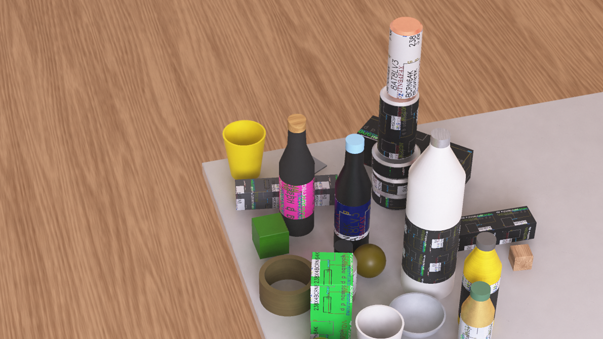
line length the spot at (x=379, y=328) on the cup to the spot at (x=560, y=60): 2.51 m.
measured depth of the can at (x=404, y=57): 2.03 m.
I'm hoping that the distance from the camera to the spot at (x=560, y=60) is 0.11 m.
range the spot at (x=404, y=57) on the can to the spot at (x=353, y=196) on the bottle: 0.24 m.
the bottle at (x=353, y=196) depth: 2.03 m.
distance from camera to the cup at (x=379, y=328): 1.92 m.
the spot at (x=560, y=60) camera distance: 4.23 m.
